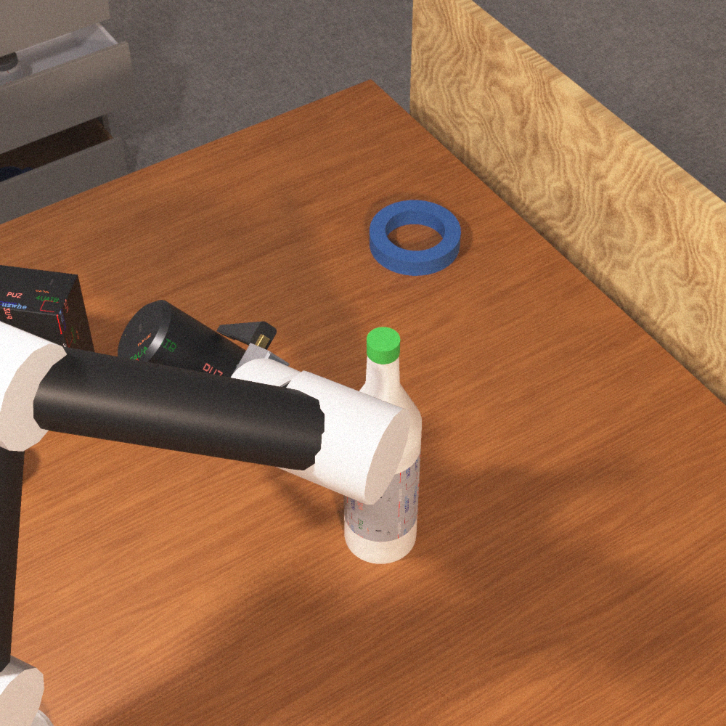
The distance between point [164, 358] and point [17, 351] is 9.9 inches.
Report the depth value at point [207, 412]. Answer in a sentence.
The camera is separated from point [207, 412] by 31.4 inches.
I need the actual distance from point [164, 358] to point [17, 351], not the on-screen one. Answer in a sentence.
The segment joining point [164, 358] and point [17, 351] has a length of 9.9 inches.
